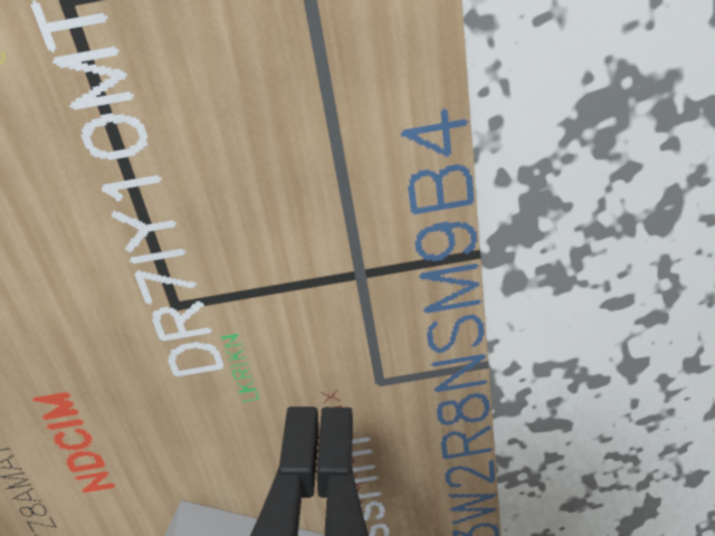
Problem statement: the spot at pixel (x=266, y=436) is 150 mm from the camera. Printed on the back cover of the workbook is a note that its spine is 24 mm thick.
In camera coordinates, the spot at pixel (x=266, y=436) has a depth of 150 mm.
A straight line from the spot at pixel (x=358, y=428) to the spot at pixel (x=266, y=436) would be 21 mm long.
